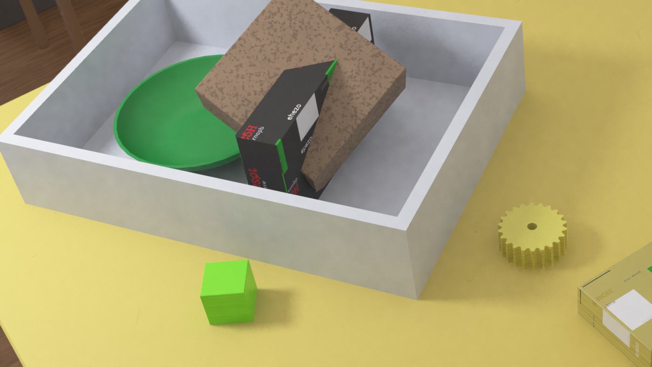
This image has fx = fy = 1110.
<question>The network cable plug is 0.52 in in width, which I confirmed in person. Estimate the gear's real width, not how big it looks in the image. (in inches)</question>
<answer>It's about 2 in across.</answer>
